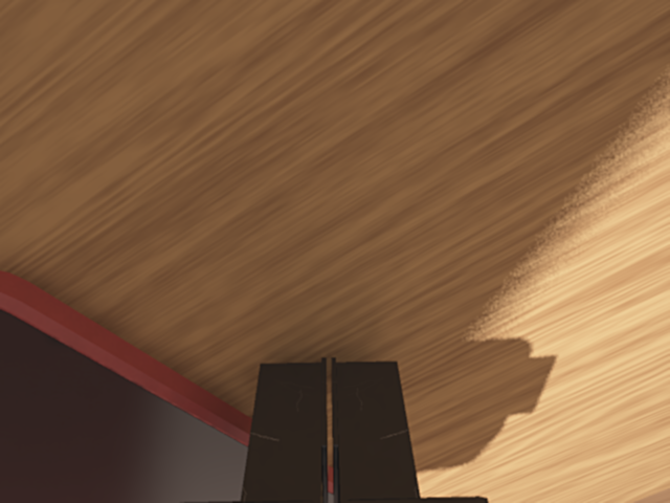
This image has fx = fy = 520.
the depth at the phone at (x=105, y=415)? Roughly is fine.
roughly 11 cm
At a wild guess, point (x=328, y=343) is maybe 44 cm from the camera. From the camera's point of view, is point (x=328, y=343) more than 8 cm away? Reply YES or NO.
YES
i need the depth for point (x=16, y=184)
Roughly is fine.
roughly 8 cm
